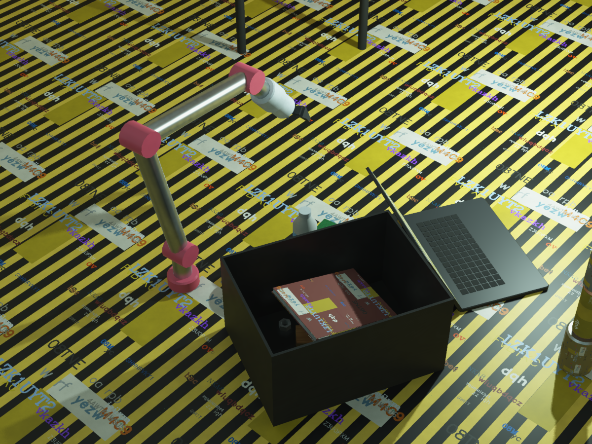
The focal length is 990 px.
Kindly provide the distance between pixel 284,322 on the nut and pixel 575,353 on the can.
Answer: roughly 2.1 feet
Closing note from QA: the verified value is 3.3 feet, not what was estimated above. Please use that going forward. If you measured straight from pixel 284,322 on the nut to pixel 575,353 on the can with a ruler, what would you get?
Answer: 3.3 feet
